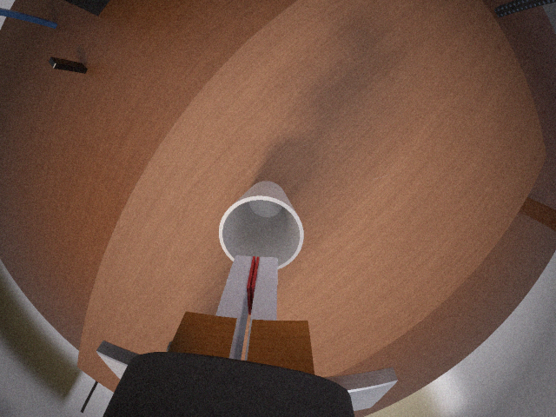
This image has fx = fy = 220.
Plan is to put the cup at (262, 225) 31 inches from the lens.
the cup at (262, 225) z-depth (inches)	10
